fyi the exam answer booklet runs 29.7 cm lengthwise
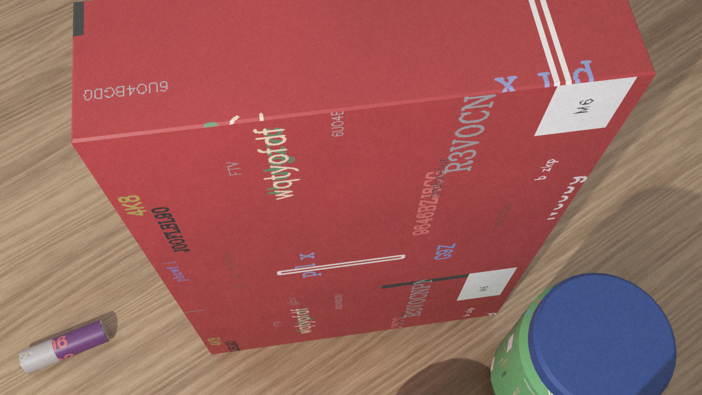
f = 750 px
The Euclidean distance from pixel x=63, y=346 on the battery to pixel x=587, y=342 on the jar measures 29.7 cm.
